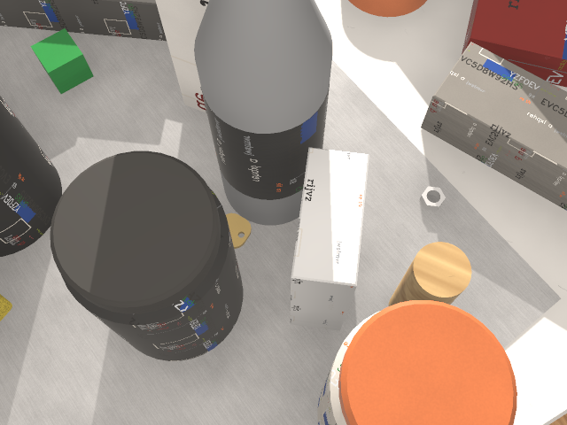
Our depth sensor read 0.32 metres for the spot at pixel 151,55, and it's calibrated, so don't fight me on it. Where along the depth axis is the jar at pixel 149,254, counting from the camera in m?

0.187 metres.

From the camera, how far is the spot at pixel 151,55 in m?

0.32 metres.

